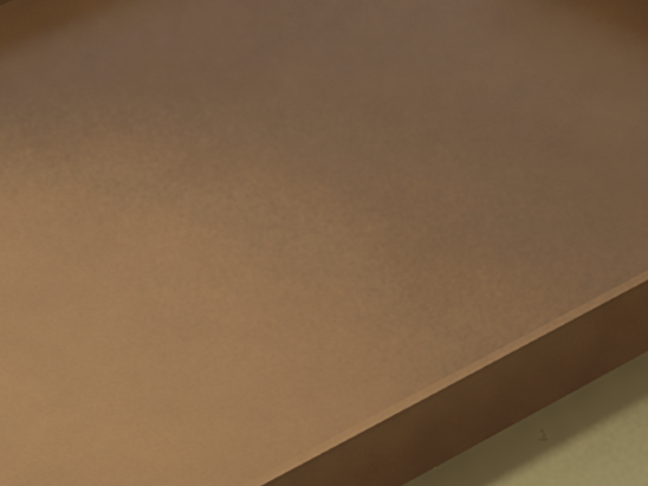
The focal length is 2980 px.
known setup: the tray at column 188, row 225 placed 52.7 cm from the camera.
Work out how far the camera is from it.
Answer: Based on your figure, 52.7 cm.
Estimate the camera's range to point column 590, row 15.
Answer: Depth: 57.7 cm.
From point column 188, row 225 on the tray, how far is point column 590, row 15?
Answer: Straight line: 10 cm.
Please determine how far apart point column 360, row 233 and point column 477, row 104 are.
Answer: I get 4.5 cm.
